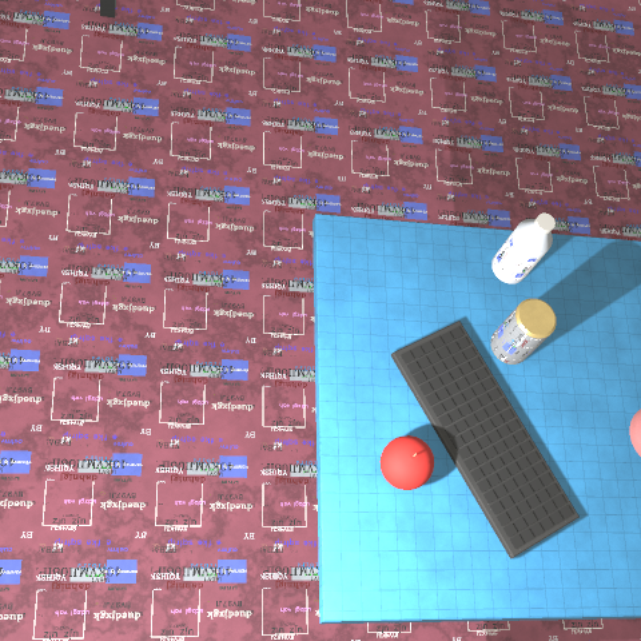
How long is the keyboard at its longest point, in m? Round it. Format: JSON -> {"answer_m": 0.4}
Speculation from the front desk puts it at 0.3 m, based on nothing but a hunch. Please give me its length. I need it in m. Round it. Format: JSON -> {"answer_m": 0.4}
